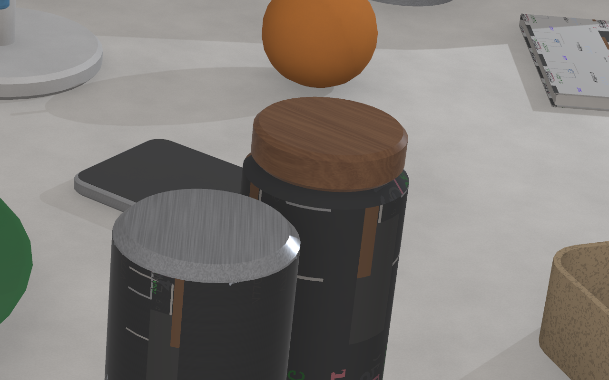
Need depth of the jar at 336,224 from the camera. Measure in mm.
623 mm.
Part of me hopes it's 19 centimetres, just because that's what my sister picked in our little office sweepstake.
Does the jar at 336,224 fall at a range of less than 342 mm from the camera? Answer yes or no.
No.
